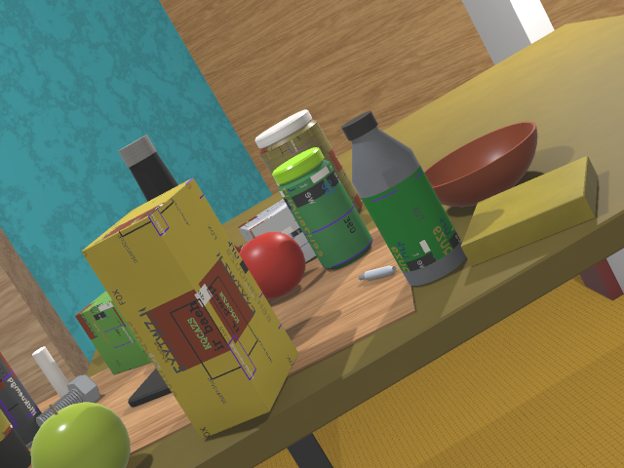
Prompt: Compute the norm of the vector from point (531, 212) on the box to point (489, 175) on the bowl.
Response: 13.9 centimeters

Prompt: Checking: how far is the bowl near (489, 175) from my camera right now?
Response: 89.4 centimeters

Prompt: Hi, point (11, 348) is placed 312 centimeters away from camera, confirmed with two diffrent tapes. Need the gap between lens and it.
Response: 312 centimeters

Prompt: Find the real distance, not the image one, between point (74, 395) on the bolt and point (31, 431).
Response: 6.1 centimeters

